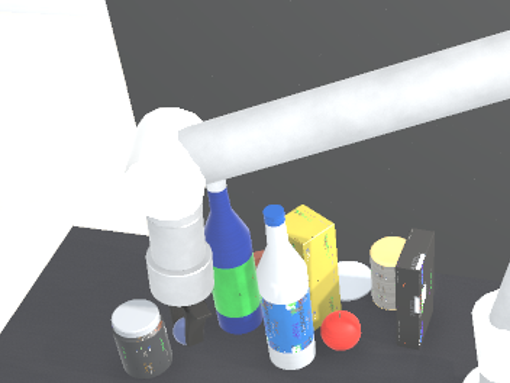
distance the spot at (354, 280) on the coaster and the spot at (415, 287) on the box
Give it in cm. ~24 centimeters
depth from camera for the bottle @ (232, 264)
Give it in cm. ~149 centimeters
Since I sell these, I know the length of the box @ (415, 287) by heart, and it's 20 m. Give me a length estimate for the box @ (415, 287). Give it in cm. About 20 centimeters, going by the photo. Is 20 m a typo?
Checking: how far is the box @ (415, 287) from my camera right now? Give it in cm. ~147 centimeters
